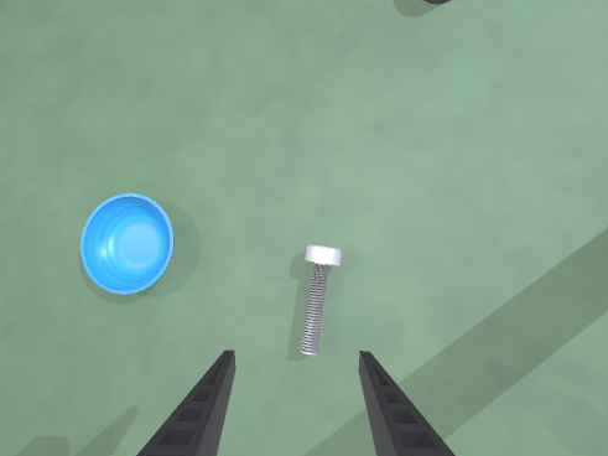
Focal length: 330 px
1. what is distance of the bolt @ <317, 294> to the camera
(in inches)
10.8
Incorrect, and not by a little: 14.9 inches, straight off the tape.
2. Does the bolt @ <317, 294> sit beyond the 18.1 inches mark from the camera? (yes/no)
No.
